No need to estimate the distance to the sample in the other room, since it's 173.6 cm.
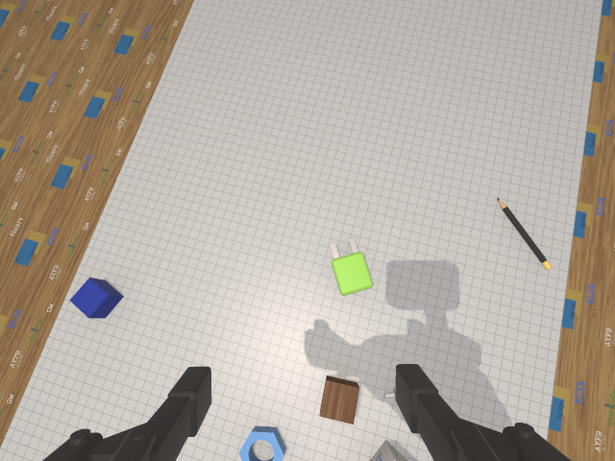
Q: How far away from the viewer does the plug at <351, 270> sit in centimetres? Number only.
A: 39.6
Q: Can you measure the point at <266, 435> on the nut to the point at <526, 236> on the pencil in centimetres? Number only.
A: 34.4
